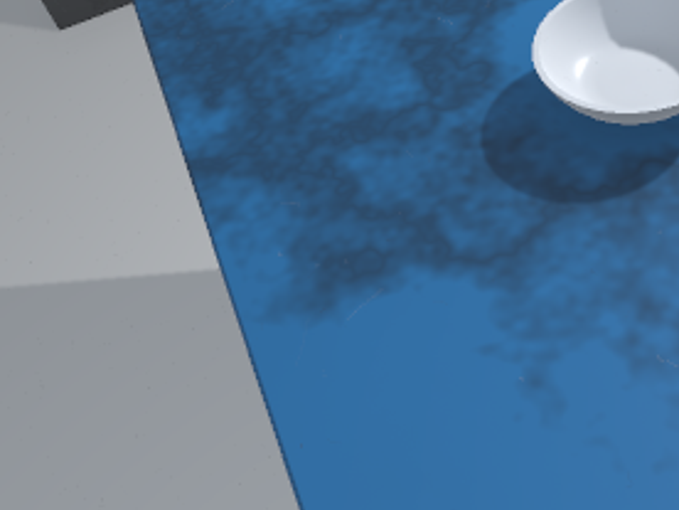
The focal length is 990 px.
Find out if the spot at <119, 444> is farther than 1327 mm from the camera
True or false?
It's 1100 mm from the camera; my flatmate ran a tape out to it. false
